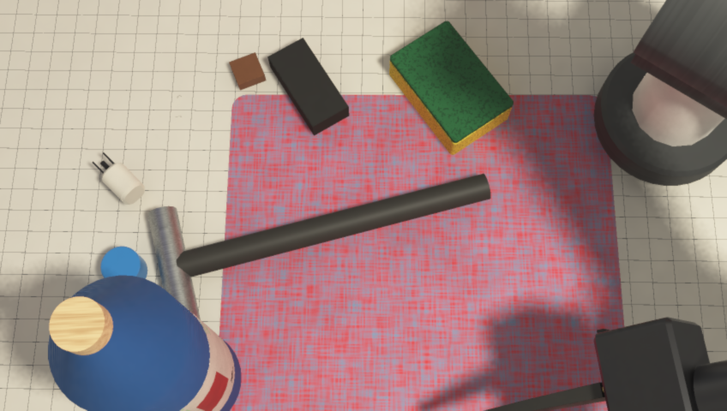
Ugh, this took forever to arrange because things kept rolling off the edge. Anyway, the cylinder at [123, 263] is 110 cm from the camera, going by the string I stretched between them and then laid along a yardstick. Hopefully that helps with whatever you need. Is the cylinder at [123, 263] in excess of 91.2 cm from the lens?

Yes

